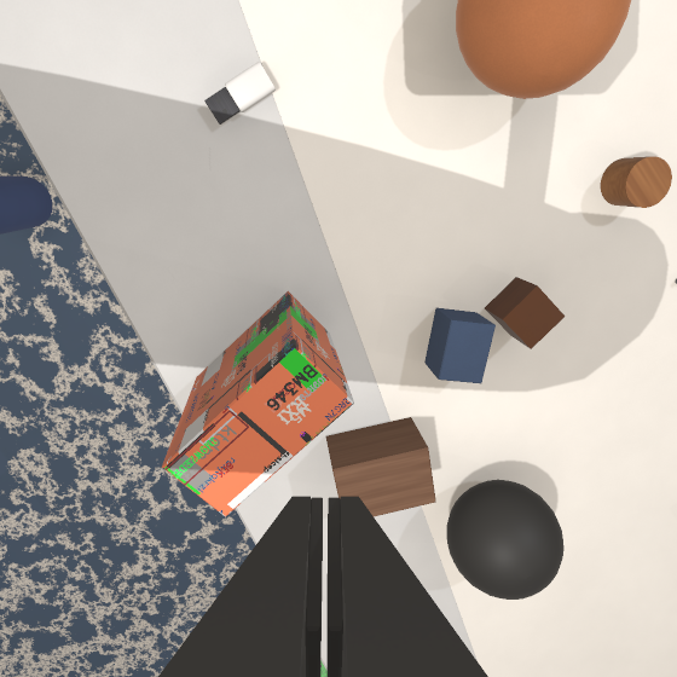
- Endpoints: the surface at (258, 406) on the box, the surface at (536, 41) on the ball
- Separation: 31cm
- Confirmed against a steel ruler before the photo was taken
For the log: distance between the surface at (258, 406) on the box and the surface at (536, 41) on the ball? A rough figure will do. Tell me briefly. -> According to the information above, 31cm.
